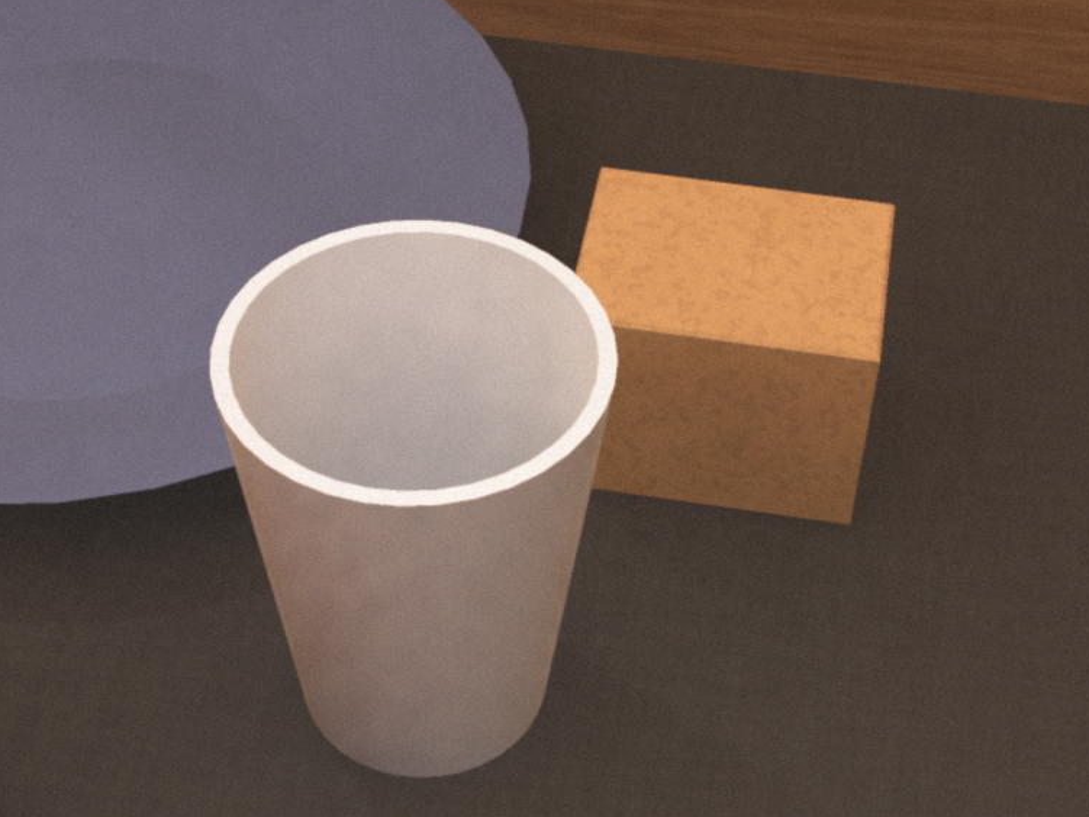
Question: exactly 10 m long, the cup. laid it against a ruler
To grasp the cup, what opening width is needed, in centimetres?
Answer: 6 centimeters.

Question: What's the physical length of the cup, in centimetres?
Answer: About 10 centimeters, going by the photo. Is 10 m a typo?

